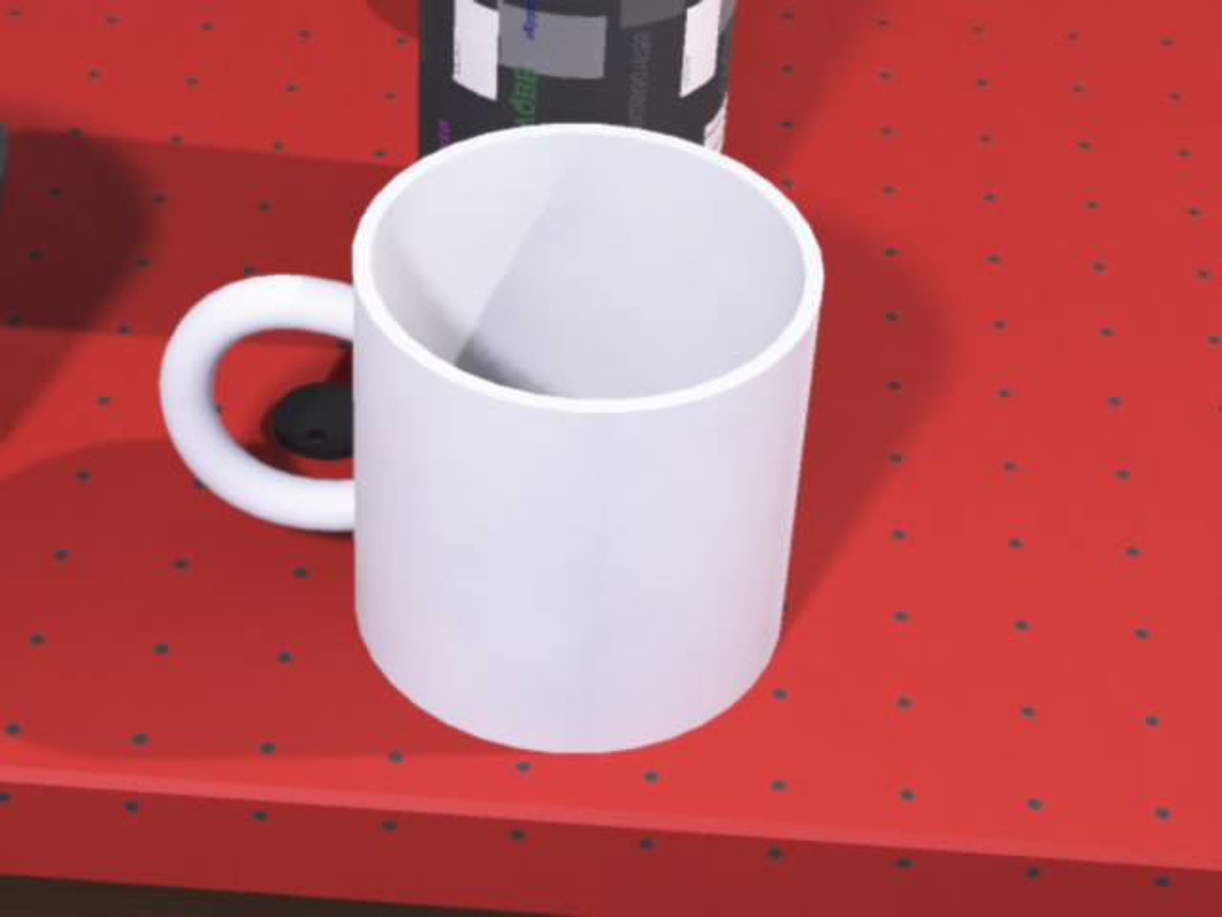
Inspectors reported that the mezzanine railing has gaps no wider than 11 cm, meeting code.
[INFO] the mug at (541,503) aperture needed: 12 cm
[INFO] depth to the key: 62.8 cm
